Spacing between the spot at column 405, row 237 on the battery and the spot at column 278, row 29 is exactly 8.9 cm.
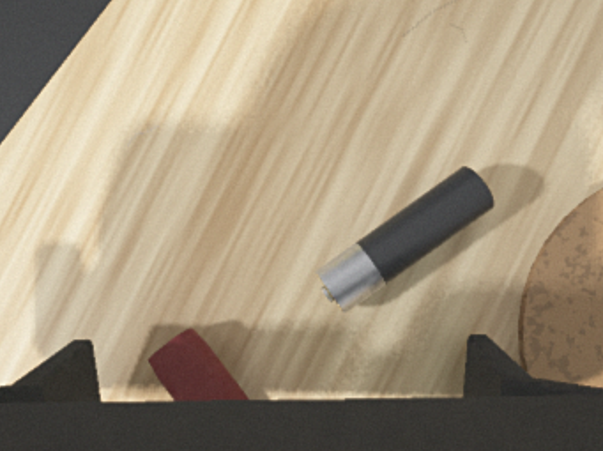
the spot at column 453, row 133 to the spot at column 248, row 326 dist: 9.7 cm.
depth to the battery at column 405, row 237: 14.6 cm.
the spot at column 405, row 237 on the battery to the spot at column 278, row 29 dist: 8.9 cm.
